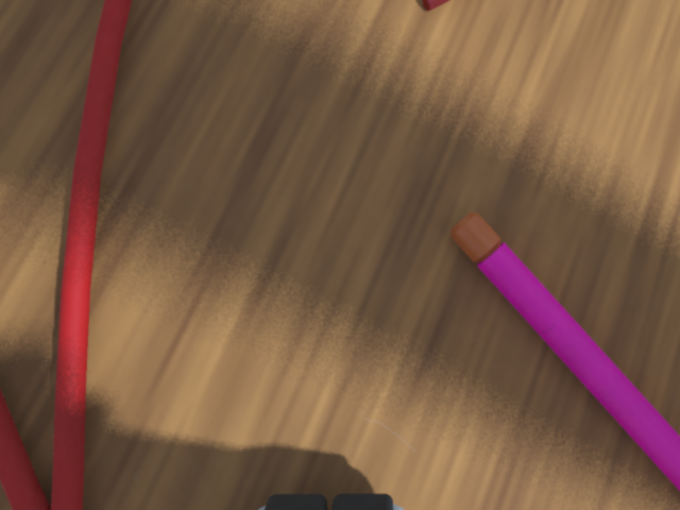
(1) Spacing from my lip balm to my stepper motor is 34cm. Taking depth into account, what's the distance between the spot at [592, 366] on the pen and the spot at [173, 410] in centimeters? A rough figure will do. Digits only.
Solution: 8
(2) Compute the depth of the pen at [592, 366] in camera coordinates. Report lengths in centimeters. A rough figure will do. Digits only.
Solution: 11
